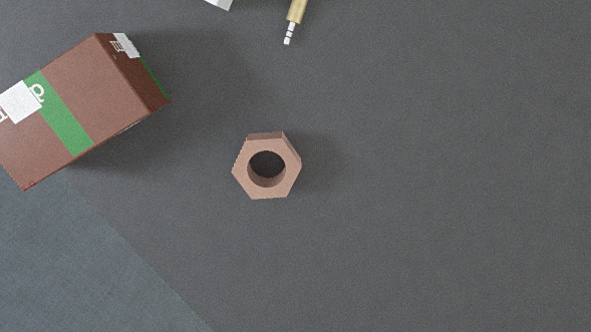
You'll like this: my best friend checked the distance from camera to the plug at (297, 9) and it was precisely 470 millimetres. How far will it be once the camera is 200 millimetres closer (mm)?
270
